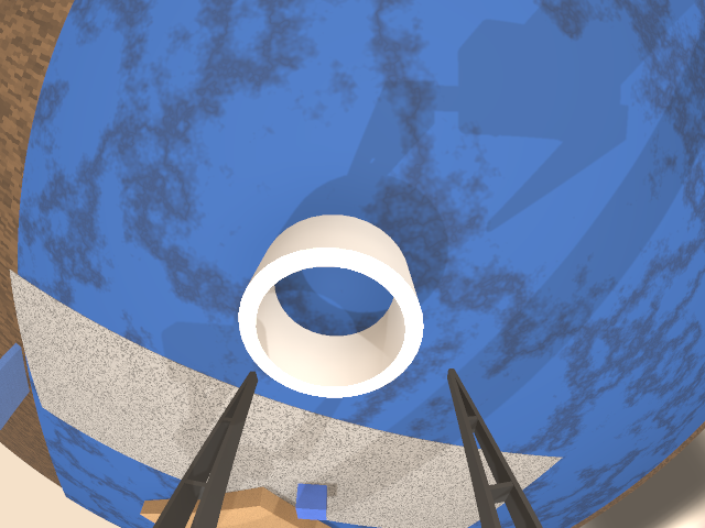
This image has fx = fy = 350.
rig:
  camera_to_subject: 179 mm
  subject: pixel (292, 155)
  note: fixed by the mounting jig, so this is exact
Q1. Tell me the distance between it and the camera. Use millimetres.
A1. 179 mm.

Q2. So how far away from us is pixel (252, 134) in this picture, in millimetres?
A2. Around 174 mm.

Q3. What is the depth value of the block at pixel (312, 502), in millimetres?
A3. Around 299 mm.

